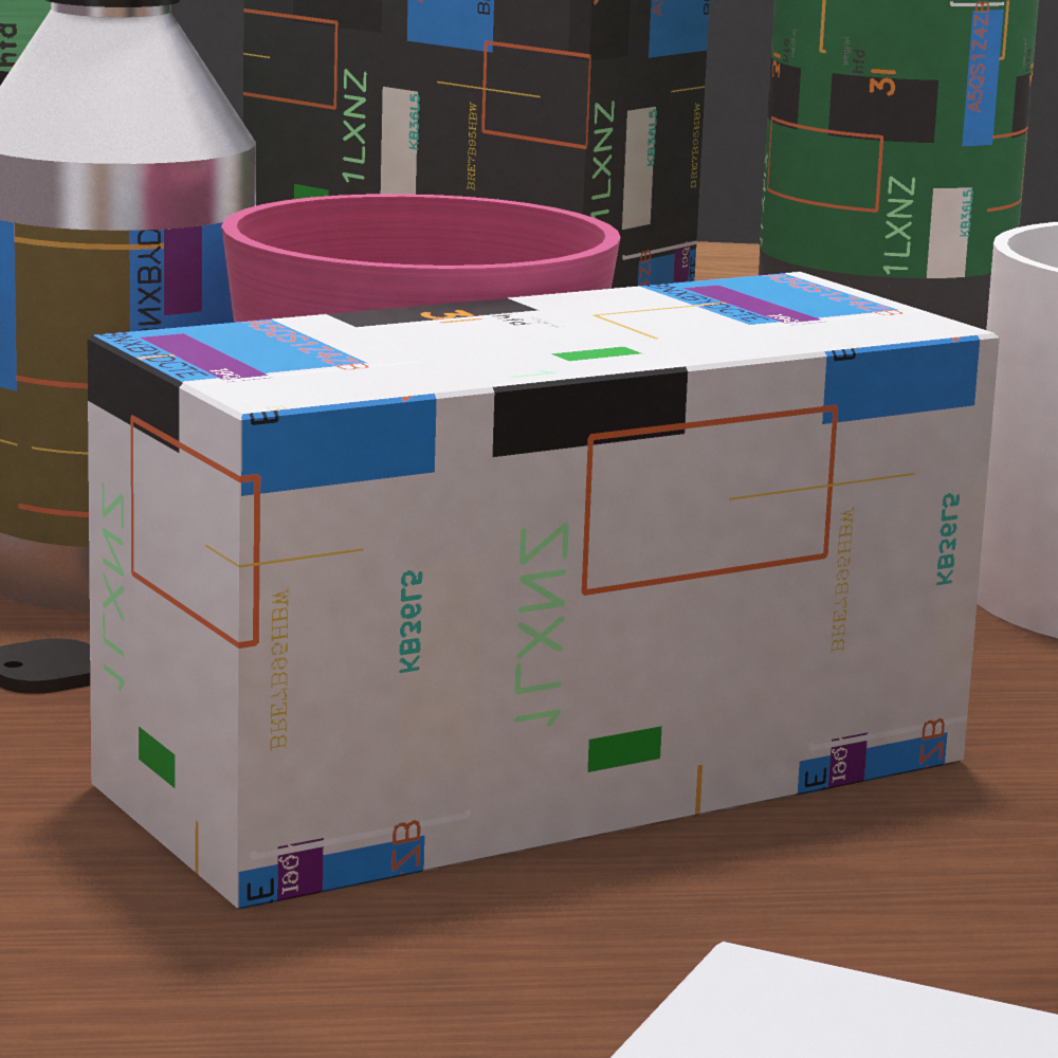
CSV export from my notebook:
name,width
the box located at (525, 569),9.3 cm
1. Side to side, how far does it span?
9.3 cm
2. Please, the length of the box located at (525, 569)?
It's 14.9 cm long.
